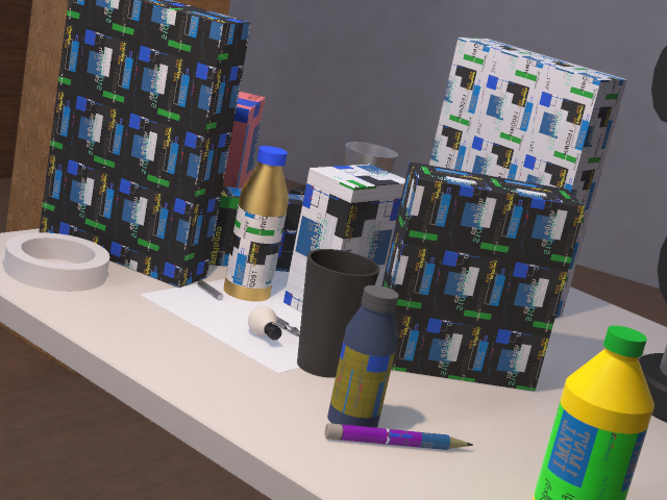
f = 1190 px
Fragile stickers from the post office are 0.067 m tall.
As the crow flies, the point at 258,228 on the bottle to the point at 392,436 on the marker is 0.325 m.
